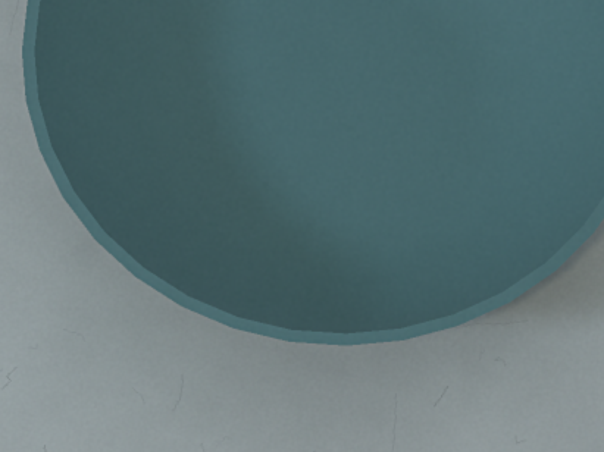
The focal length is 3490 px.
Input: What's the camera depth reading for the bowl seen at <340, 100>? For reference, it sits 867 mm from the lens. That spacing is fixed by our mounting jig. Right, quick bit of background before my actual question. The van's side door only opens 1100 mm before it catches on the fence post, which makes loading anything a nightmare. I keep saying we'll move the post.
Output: 867 mm
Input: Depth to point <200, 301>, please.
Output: ~812 mm
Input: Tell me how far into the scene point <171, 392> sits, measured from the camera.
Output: ~842 mm
